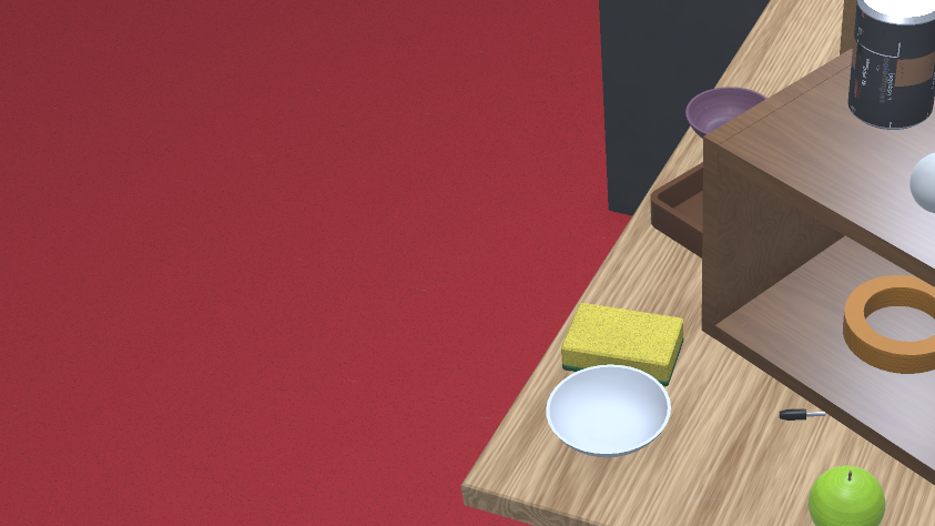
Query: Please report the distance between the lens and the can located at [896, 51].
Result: 1.22 m.
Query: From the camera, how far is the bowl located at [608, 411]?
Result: 1.36 m.
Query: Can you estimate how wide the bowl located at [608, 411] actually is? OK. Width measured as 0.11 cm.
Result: Roughly 0.11 m. The 0.11 cm figure must have the wrong number or unit.
